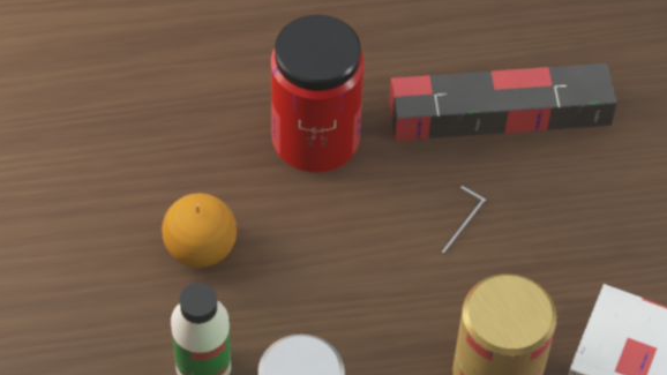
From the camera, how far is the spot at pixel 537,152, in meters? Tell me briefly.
It's roughly 1.68 metres from the lens.

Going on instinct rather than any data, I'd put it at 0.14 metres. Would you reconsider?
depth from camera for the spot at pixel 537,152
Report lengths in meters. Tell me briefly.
It's about 1.68 metres away.

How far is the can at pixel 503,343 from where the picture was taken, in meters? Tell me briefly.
The depth is 1.44 metres.

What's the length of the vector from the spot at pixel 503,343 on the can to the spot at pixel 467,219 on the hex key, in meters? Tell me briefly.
About 0.21 metres.

